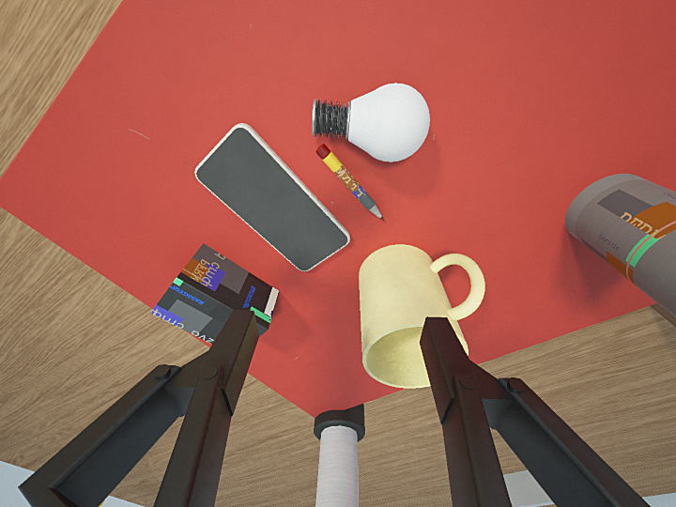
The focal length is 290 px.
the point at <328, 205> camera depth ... 27.2 cm
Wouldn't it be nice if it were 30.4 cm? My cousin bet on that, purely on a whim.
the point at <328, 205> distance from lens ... 27.2 cm
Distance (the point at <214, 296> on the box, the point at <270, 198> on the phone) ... 10.6 cm
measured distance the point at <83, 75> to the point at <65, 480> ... 27.4 cm
